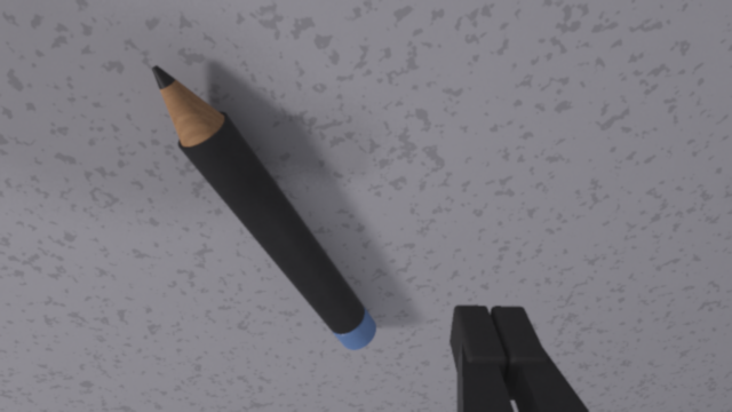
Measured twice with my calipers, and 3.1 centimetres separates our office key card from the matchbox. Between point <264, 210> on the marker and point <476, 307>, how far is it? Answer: From point <264, 210> on the marker to point <476, 307> it is 8.4 centimetres.
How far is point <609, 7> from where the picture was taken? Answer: The distance from the camera to point <609, 7> is 14.7 centimetres.
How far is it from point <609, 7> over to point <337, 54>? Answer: Between point <609, 7> and point <337, 54>, the distance is 8.2 centimetres.
